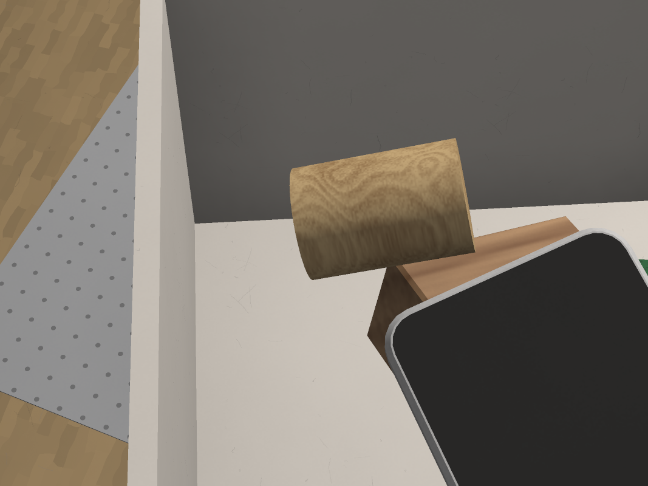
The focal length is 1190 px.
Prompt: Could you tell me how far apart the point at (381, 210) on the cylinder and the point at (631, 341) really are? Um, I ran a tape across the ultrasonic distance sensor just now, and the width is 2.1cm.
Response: 7.1cm.

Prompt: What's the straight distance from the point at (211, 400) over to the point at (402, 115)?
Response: 11.4cm.

